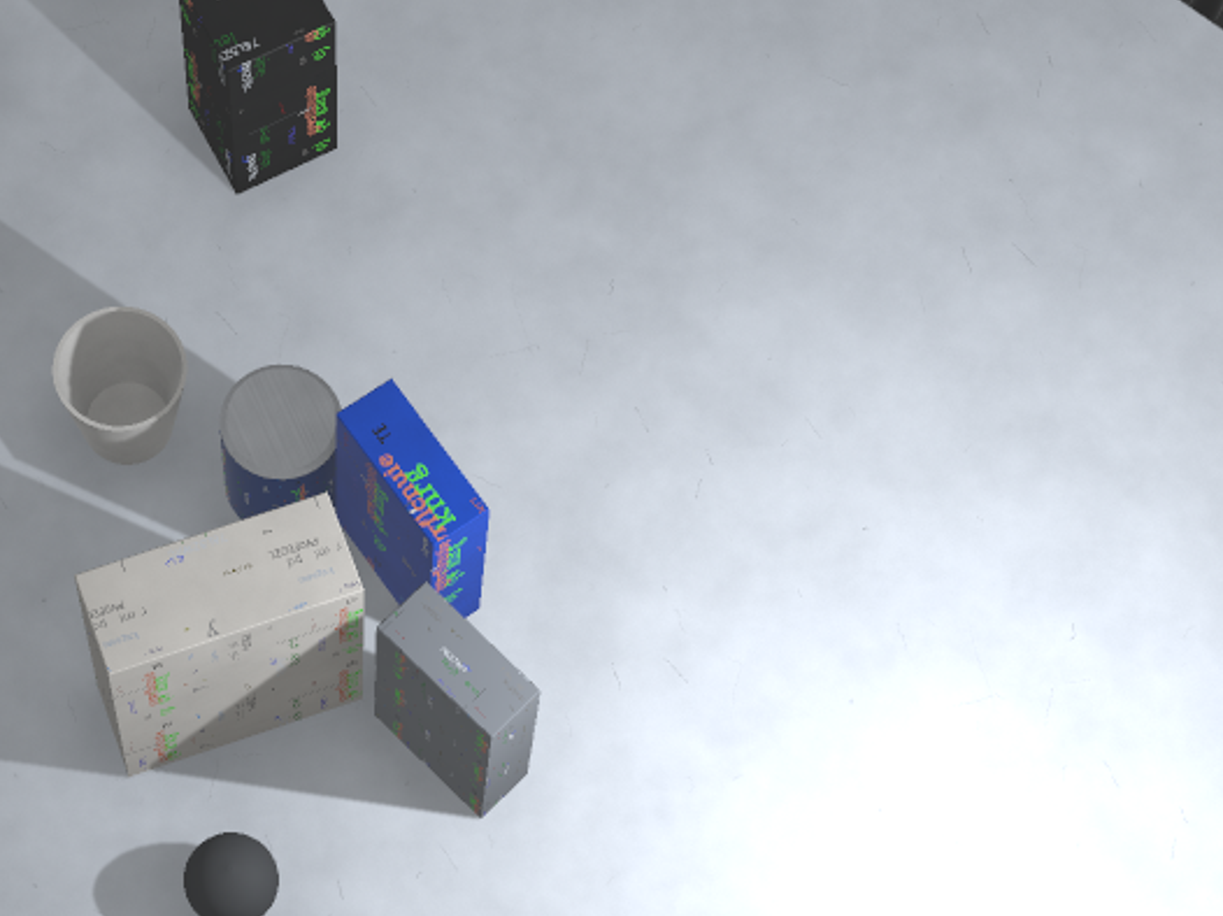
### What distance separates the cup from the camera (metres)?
Roughly 2.34 metres.

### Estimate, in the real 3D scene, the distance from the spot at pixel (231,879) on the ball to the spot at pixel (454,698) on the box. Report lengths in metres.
Close to 0.19 metres.

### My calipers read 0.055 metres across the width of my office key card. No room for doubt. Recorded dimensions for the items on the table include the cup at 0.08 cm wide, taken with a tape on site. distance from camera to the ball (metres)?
2.17 metres from the camera.

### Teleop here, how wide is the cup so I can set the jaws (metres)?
That 0.08 cm doesn't fit this picture. I'd estimate 0.08 metres.

